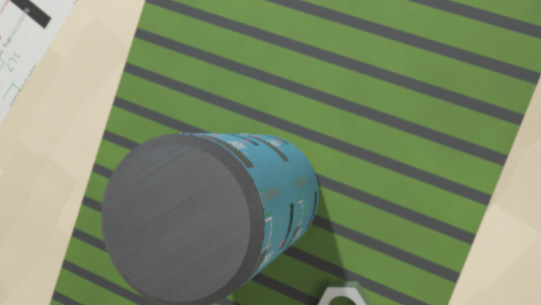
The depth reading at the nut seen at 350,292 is 29.9 cm.
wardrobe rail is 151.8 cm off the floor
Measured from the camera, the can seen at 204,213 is 20.3 cm away.
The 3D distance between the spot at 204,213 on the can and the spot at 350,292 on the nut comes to 12.8 cm.
